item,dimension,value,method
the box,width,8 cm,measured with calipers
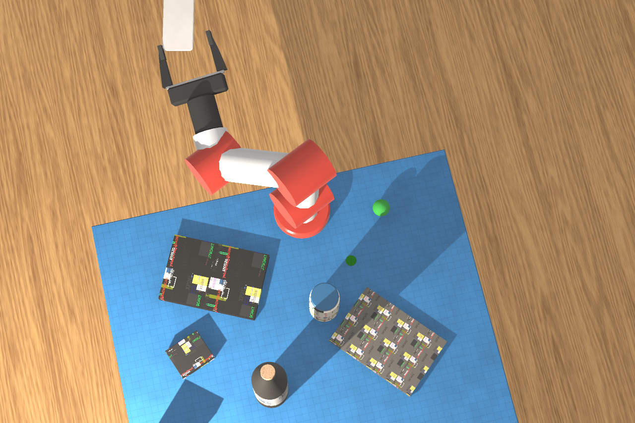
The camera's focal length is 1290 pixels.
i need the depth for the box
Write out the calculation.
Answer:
Actual size ≈ 8.0 cm (from the question)
Edge pixels: (174, 364), (206, 344)
Size in the image = √((206 − 174)² + (364 − 344)²) = 38 px
Depth = focal length × actual size ÷ size in the image = 1290 × 8.0 ÷ 38 = 271.6 cm
